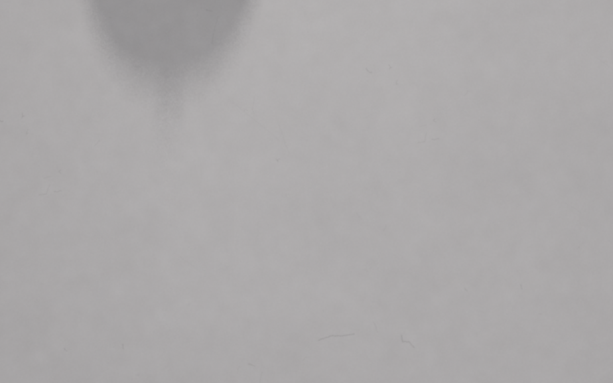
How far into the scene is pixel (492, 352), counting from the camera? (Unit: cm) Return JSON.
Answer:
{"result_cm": 27.8}
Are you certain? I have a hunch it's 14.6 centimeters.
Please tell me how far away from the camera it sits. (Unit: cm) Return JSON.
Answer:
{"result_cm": 27.8}
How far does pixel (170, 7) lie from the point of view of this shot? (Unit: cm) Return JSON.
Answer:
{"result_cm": 32.4}
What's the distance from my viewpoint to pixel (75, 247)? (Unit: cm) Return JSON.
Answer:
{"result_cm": 29.4}
